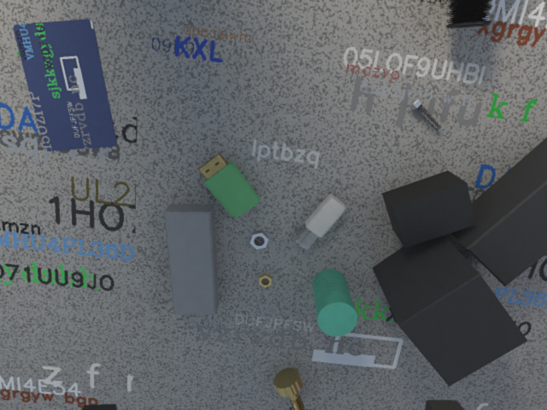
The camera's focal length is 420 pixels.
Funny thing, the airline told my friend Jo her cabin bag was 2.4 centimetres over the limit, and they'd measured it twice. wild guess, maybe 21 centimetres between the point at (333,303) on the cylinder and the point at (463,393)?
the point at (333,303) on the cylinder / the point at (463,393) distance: 18.9 centimetres
